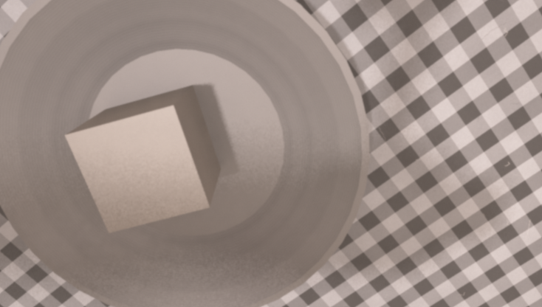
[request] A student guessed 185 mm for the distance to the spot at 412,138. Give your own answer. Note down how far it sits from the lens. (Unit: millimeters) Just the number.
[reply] 193
